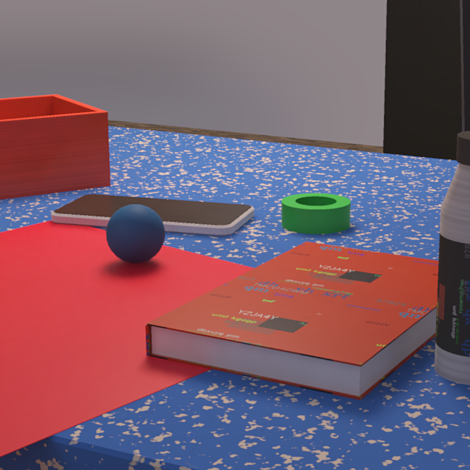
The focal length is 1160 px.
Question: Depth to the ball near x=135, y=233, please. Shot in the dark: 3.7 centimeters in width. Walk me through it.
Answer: True size: about 3.9 cm
Endpoints: (106, 233), (164, 233)
Apparent size = 164 - 106 = 58 px
Distance from the camera = focal length * true size / apparent size = 1160 * 3.9 / 58 = 78.0 cm
